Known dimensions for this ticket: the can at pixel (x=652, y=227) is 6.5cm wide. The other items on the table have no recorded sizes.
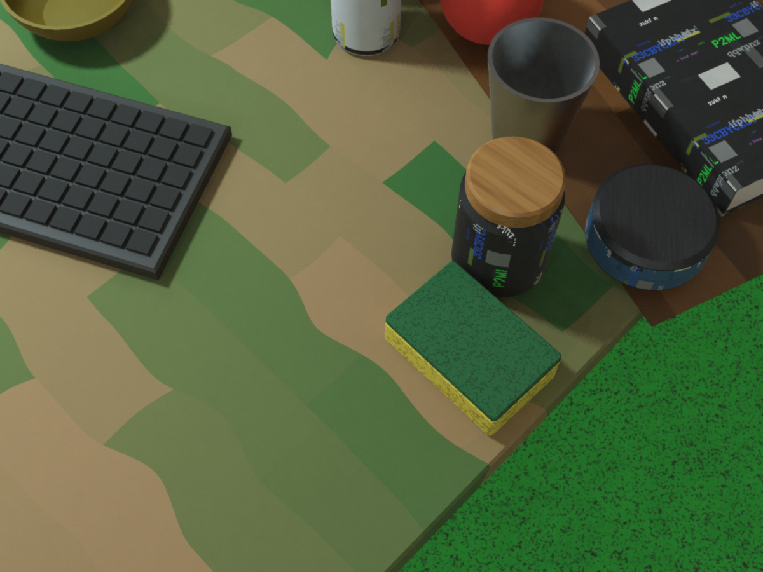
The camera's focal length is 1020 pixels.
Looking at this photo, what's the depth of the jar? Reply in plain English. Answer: That's 46.8cm.
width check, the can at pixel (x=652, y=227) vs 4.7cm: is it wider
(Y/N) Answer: Y
